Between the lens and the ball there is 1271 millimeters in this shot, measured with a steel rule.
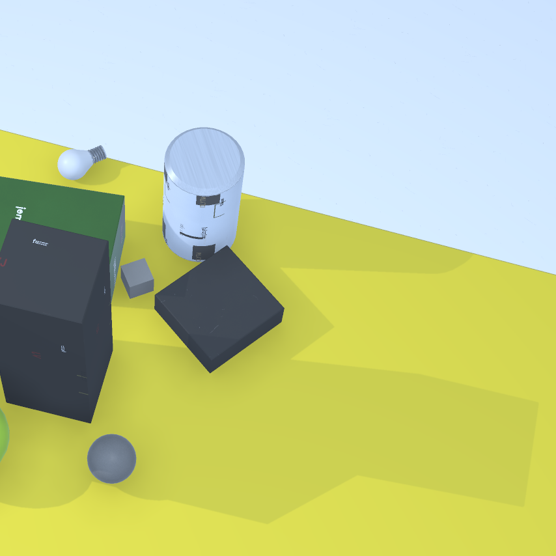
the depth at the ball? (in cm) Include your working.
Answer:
Distance ≈ 127.1 cm (as stated)
Answer: 127.1 cm
